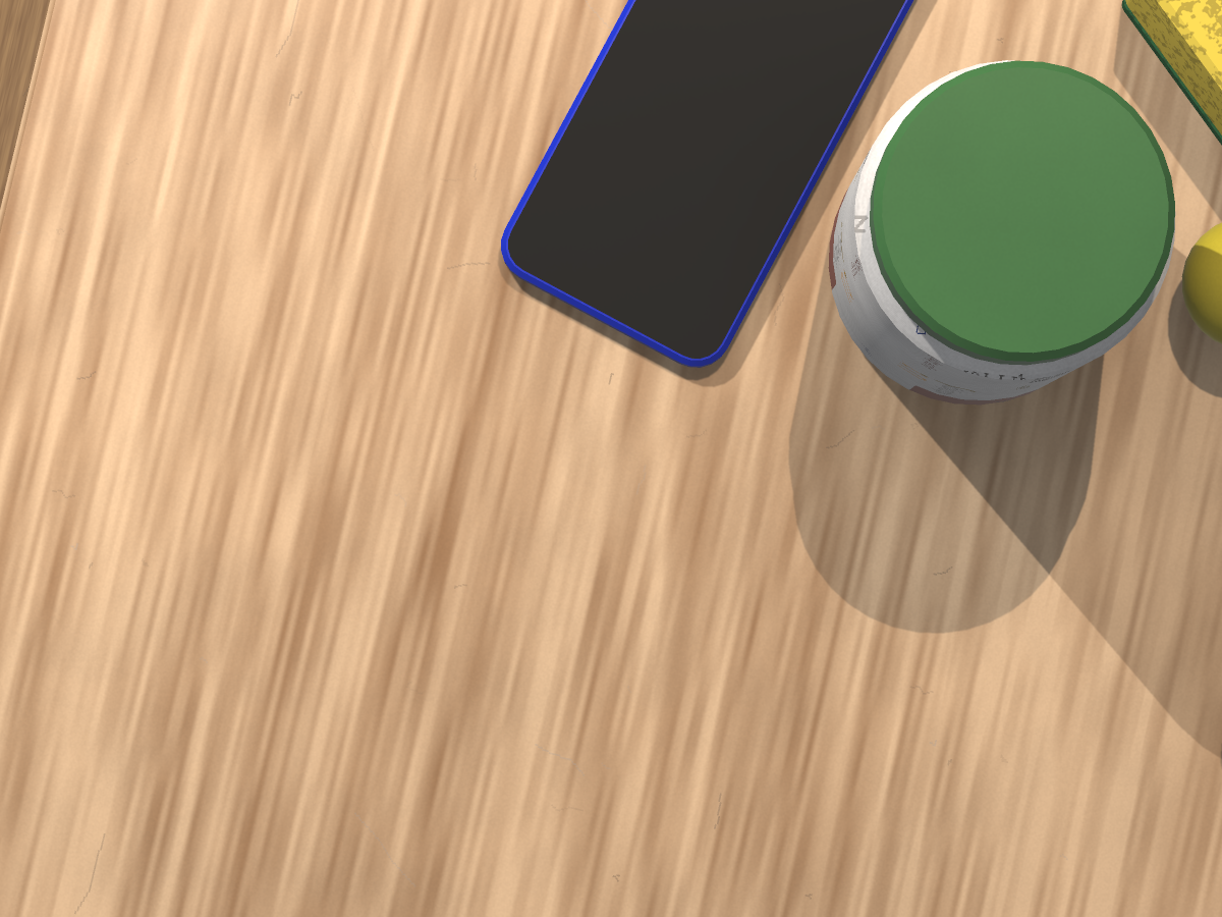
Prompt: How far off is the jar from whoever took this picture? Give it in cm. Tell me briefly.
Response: Around 79 centimetres.

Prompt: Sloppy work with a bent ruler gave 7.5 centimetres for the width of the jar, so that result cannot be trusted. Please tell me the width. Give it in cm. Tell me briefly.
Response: Maybe 8 centimetres.

